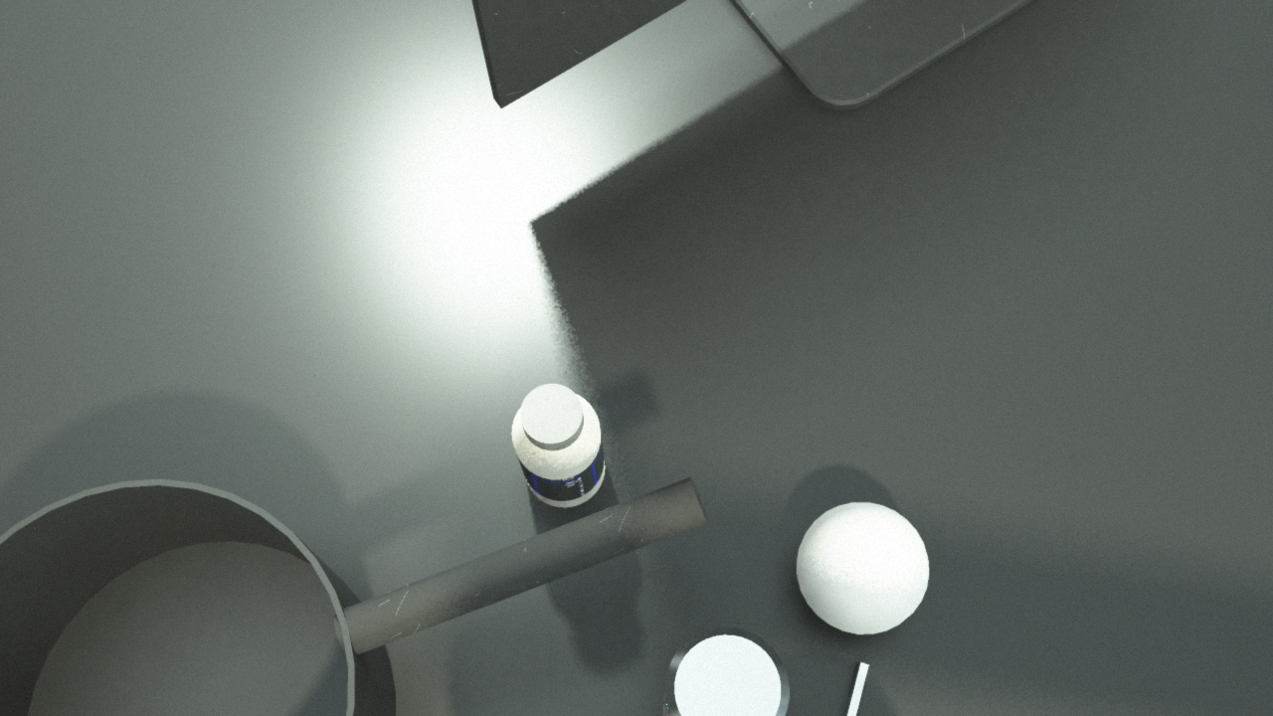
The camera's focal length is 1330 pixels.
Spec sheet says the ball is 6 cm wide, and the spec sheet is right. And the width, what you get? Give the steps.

Physical size = 6.0 cm (your figure)
So the width is 6.0 cm.
